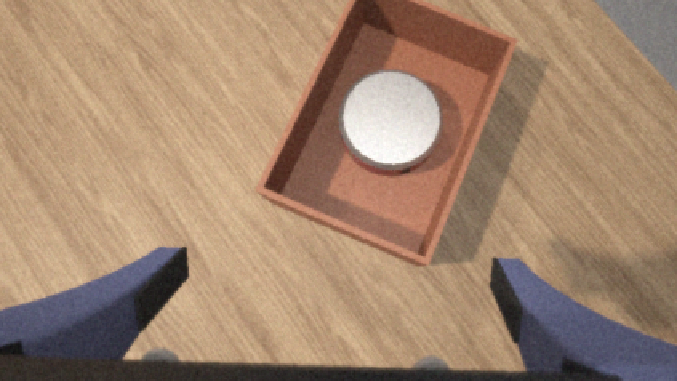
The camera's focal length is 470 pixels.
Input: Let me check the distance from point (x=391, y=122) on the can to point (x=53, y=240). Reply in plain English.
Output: Approximately 289 mm.
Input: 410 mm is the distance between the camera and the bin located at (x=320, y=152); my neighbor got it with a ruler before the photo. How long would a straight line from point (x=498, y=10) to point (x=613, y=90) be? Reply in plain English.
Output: I get 131 mm.
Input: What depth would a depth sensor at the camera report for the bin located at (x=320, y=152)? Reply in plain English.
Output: The depth is 410 mm.
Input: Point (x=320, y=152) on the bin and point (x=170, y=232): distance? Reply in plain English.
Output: 140 mm
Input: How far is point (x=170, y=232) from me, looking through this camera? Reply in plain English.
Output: It's 408 mm away.
